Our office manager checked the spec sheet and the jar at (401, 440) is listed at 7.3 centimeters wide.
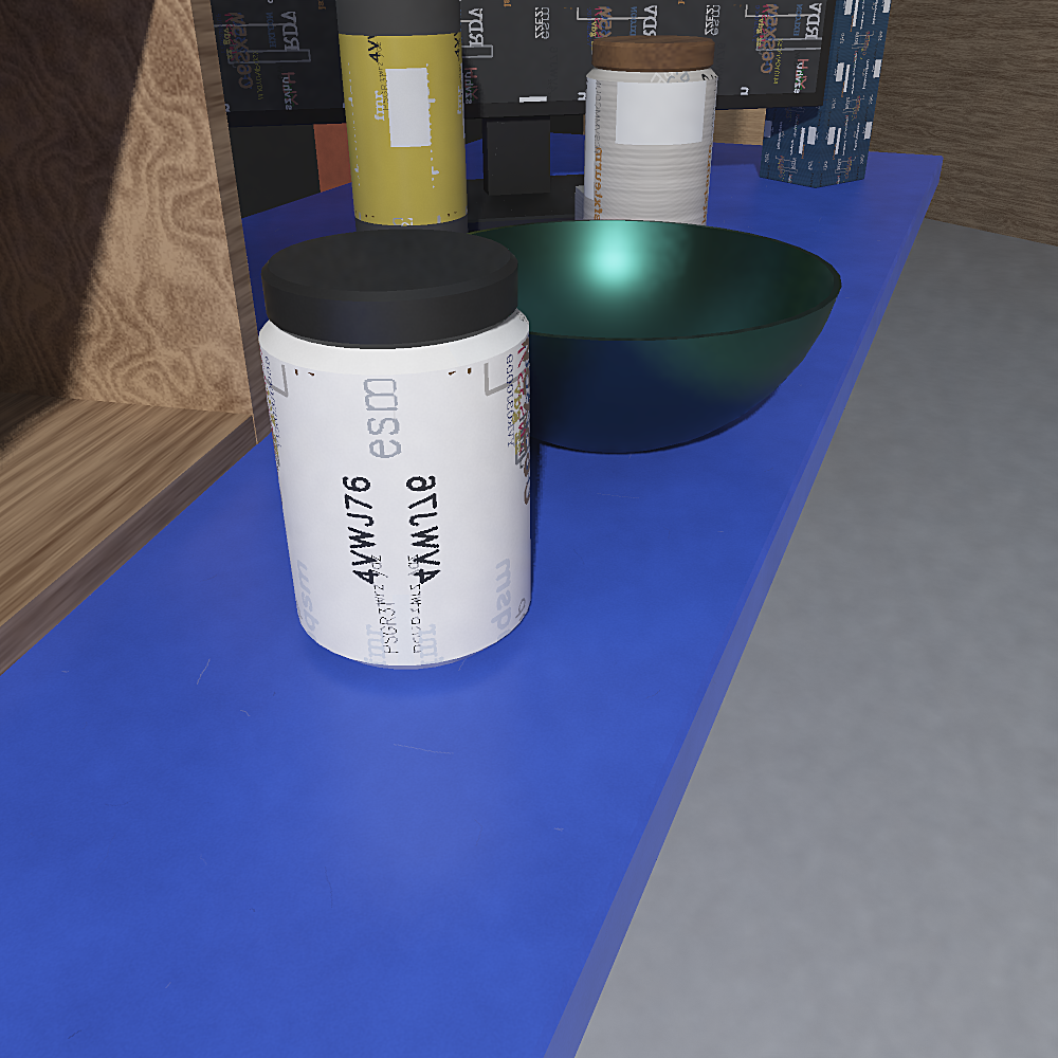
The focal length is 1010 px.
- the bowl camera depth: 53 centimeters
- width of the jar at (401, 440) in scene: 7.3 centimeters
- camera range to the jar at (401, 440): 26.6 centimeters
